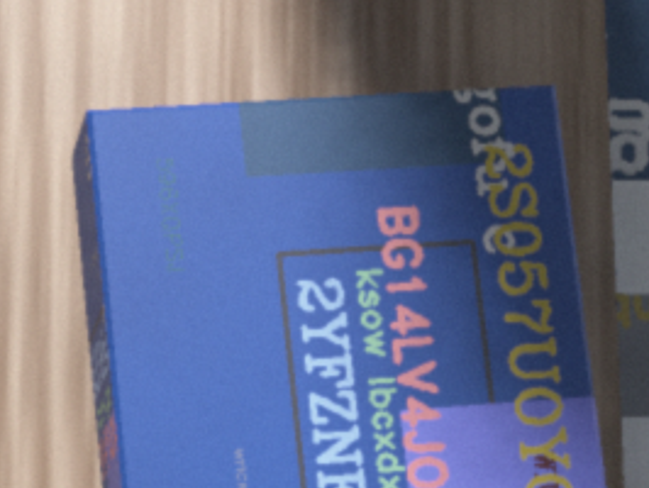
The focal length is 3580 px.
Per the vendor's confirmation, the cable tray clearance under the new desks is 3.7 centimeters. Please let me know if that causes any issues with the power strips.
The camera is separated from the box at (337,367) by 53.2 centimeters.
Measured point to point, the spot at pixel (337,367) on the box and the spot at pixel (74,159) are 5.7 centimeters apart.
